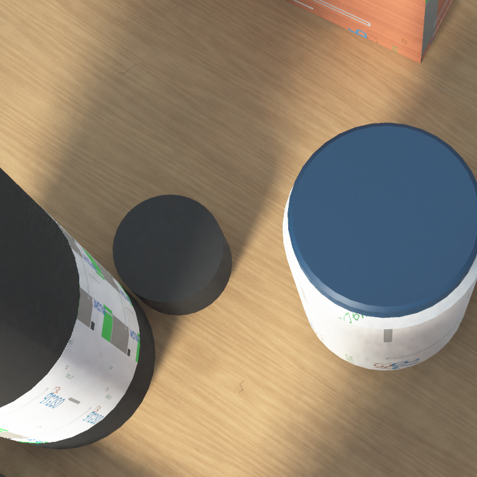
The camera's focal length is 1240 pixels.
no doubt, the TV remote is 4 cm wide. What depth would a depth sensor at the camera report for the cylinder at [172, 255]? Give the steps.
Real span ≈ 6.0 cm
Edge pixels: (130, 210), (217, 298)
Span in the image = √((217 - 130)² + (298 - 210)²) = 124 px
Distance from the camera = focal length · real span / span in the image = 1240 · 6.0 / 124 = 60.0 cm
